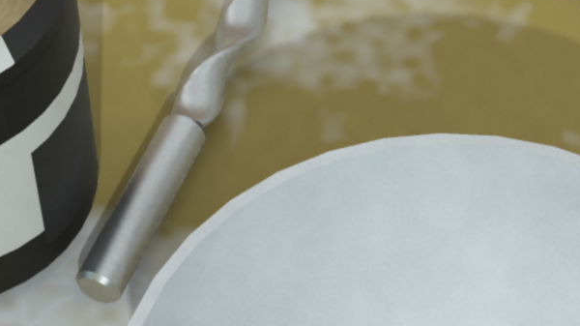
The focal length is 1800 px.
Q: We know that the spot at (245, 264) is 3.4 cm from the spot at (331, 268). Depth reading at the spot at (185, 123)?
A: 66.1 cm
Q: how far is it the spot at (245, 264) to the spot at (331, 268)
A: 3.4 cm
